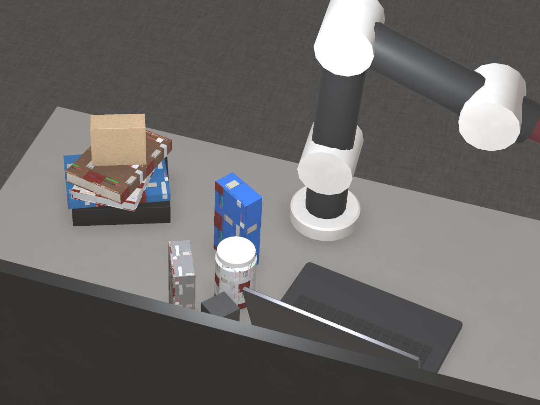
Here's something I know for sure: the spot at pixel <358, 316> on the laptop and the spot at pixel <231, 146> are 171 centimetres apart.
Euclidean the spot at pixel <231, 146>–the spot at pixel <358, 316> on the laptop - 171 centimetres.
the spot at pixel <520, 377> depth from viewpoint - 251 centimetres.
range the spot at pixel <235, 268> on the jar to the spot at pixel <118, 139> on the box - 38 centimetres.
